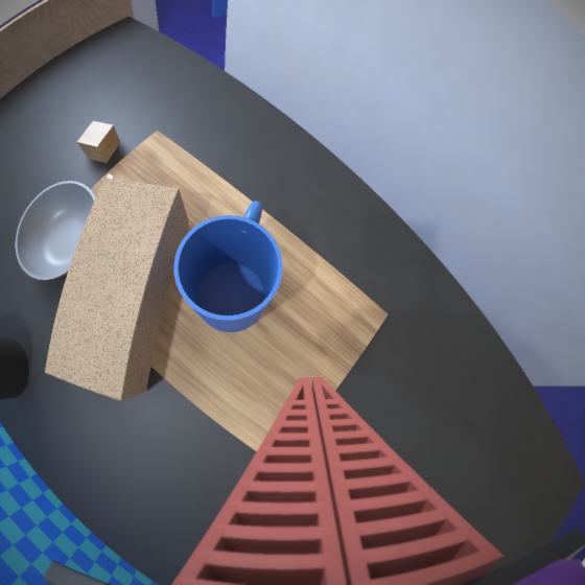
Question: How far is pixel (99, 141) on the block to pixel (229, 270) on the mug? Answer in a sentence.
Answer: The segment joining pixel (99, 141) on the block and pixel (229, 270) on the mug has a length of 23 centimetres.

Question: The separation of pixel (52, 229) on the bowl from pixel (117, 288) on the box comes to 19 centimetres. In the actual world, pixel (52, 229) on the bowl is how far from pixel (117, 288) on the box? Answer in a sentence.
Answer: Measured in 3D, the distance from pixel (52, 229) on the bowl to pixel (117, 288) on the box is 19 centimetres.

